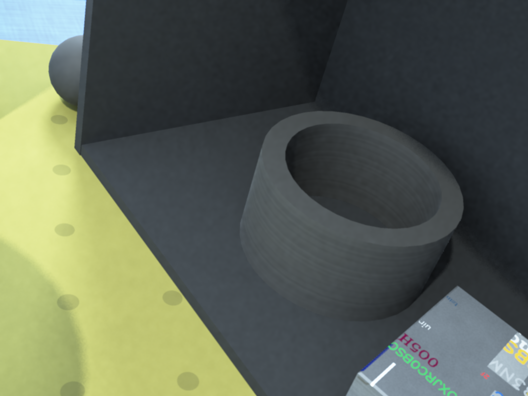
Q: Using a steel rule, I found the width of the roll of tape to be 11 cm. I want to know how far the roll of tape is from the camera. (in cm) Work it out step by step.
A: Real size ≈ 11.0 cm (from the question)
Opposite edges: (250, 188), (445, 246)
Apparent size = sqrt((445 - 250)^2 + (246 - 188)^2) = 203 px
Focal length ≈ 690 px
Distance = focal length * real size / apparent size = 690 * 11.0 / 203 = 37.4 cm
